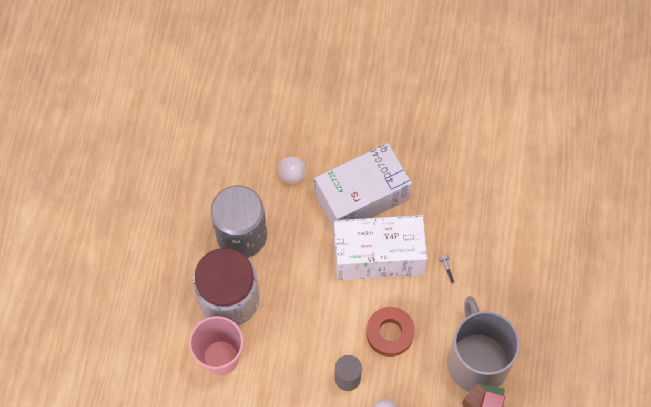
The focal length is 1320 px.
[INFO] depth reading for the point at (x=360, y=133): 1.98 m
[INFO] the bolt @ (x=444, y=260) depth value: 1.9 m
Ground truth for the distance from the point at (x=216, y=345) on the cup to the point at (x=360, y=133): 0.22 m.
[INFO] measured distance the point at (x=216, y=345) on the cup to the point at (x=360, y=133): 0.22 m
